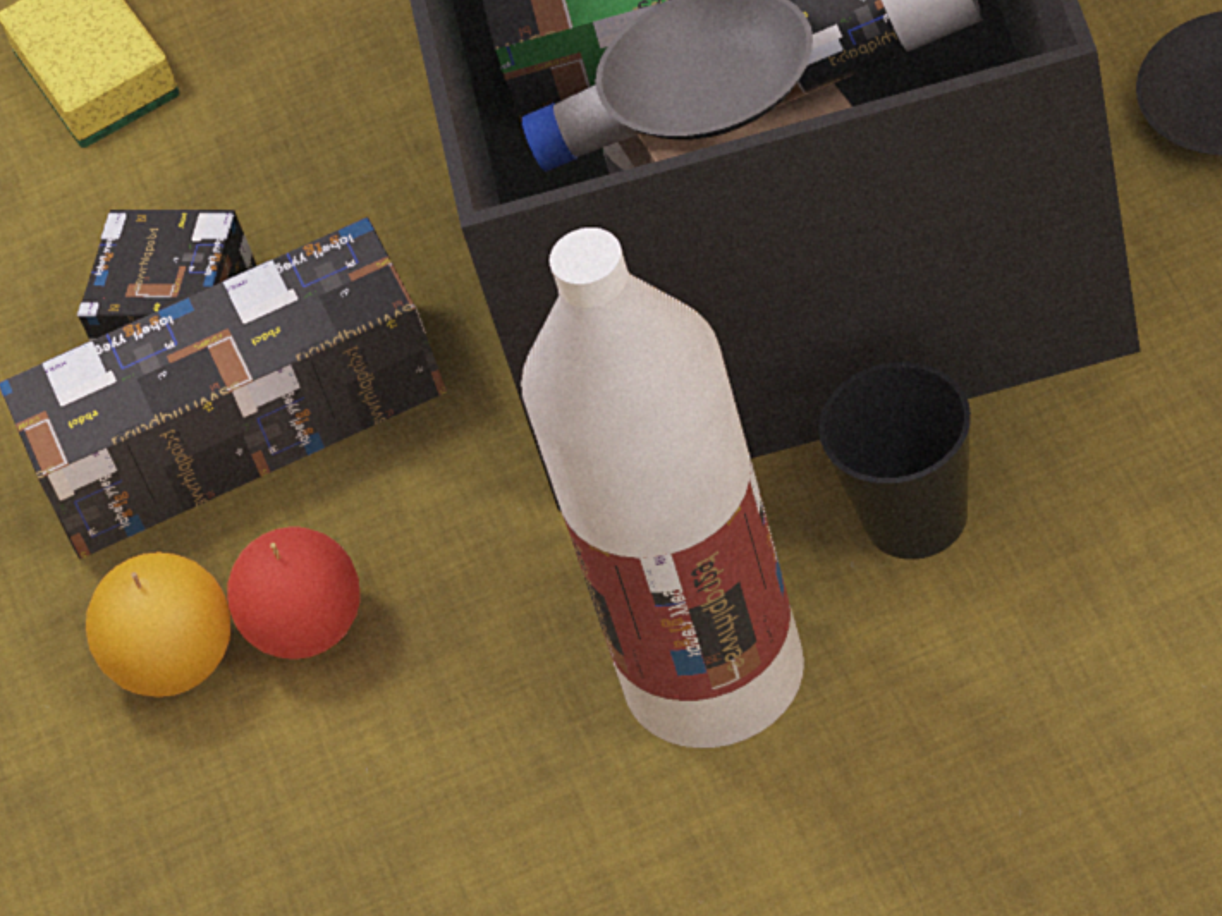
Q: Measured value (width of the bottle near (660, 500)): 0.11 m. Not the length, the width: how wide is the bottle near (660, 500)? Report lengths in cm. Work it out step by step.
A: Real size ≈ 11.0 cm, as given
There's nothing to calculate: the width is 11.0 cm.
